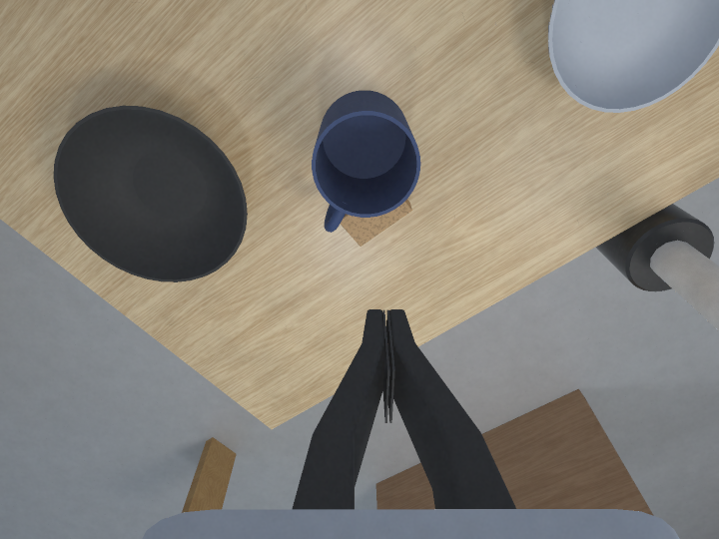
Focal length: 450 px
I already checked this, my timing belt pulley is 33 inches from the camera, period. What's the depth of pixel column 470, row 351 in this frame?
55.3 inches
